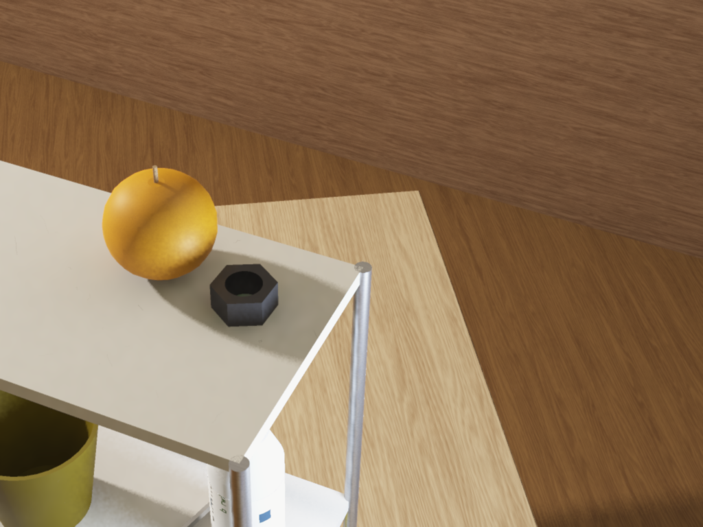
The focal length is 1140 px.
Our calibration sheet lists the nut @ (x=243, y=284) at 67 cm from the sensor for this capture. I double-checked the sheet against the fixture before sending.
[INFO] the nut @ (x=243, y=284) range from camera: 67 cm
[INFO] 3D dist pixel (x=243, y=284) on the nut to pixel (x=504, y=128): 253.7 cm
